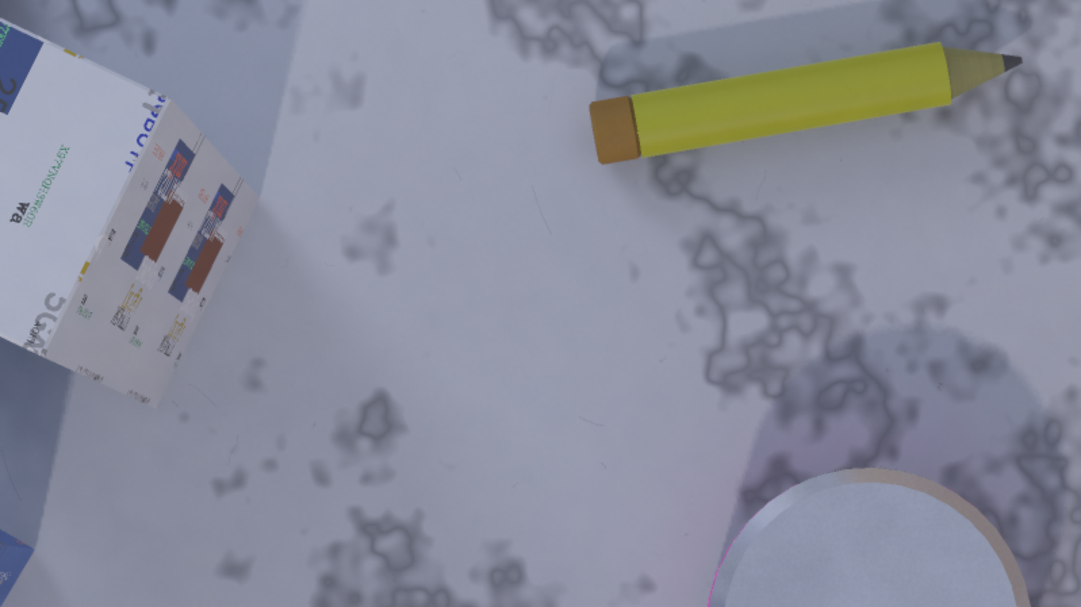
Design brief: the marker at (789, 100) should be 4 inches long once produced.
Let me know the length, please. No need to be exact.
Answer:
5 inches
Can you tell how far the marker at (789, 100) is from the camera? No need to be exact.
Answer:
40 inches
